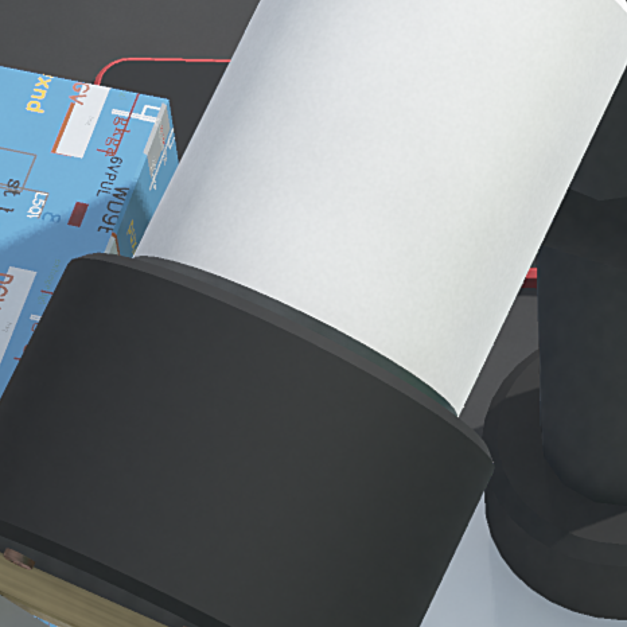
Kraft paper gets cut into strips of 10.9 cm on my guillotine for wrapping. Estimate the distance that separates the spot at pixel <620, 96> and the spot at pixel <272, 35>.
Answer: Around 20.6 cm
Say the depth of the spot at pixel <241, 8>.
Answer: Around 109.5 cm
